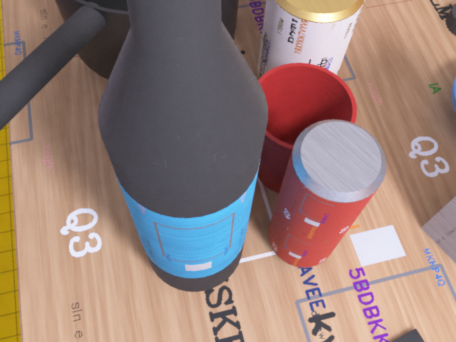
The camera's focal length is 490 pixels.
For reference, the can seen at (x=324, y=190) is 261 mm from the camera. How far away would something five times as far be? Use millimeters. 1305 mm
